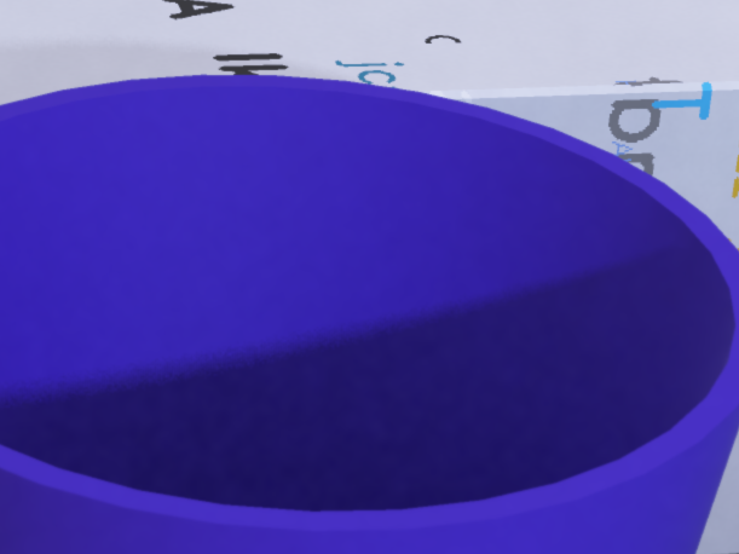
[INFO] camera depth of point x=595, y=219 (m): 0.329
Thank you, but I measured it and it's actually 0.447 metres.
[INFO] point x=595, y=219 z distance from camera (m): 0.447
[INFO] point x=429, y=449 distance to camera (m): 0.473
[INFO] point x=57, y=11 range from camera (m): 0.529
